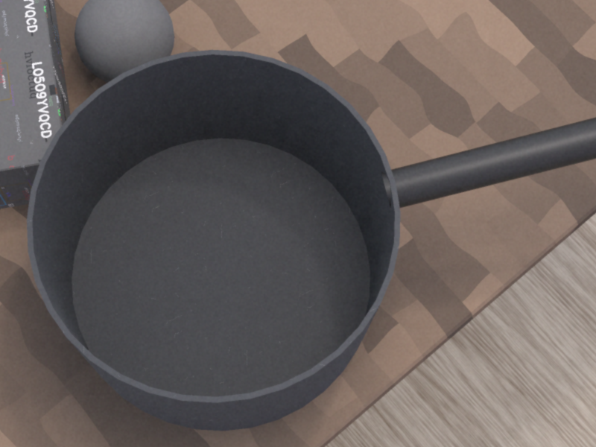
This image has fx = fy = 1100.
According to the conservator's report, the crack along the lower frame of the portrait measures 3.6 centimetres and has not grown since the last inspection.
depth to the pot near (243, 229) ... 70.5 centimetres
